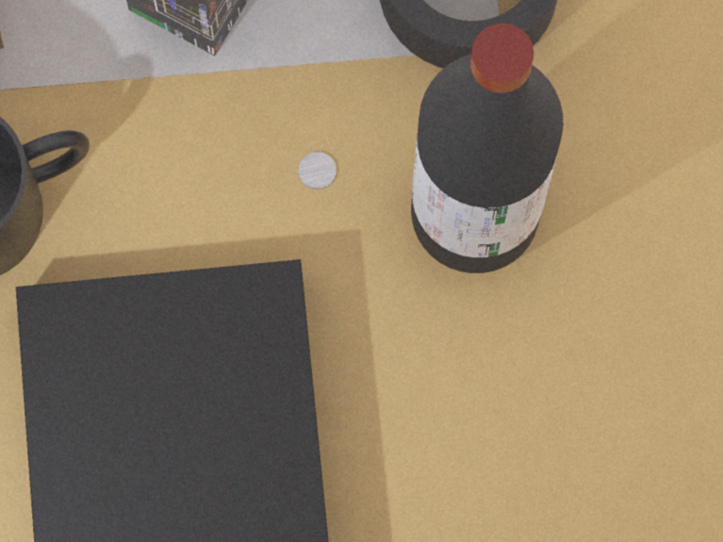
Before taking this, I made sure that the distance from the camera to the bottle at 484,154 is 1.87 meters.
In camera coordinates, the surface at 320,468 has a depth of 2.05 meters.
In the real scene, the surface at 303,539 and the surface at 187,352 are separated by 0.16 meters, point to point.
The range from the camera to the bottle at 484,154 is 1.87 meters.
